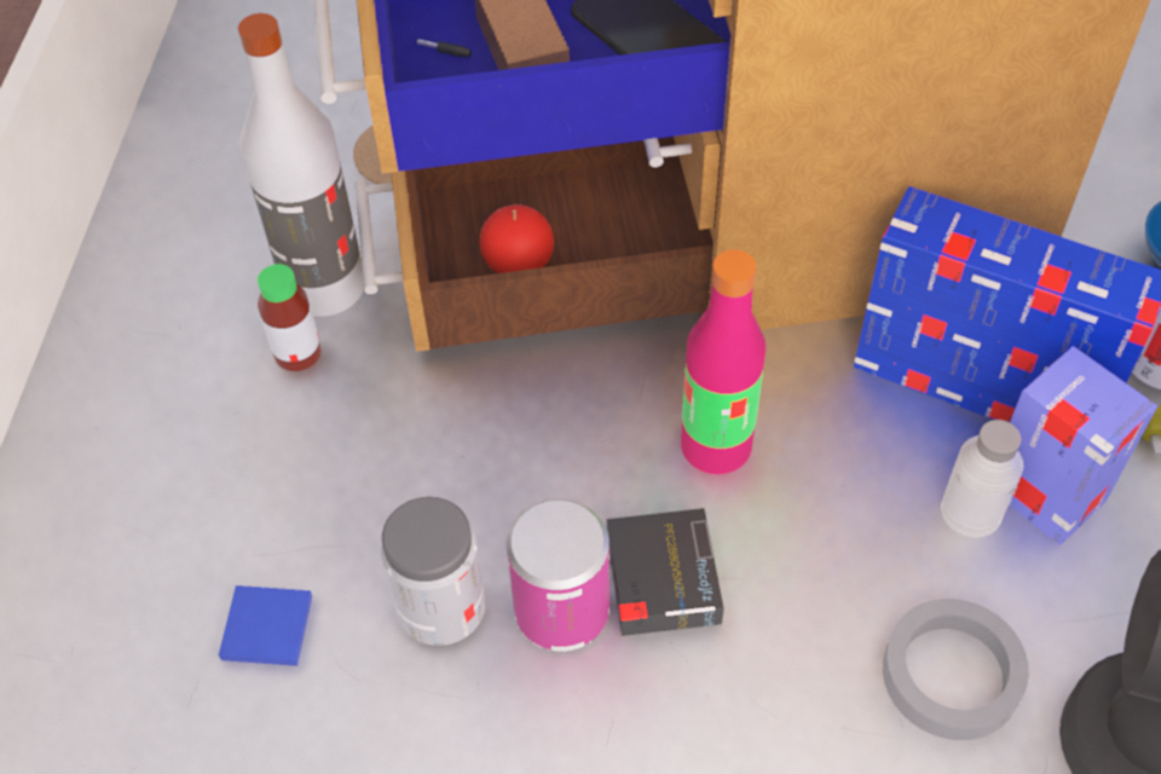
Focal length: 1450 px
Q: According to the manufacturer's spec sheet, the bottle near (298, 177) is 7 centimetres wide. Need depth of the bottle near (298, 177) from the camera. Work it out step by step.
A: True size = 7.0 cm (from the question)
Opposite edges: (249, 176), (338, 151)
Size in the image = √((338 - 249)² + (176 - 151)²) = 92 px
Depth = focal length · true size / size in the image = 1450 · 7.0 / 92 = 110.3 cm
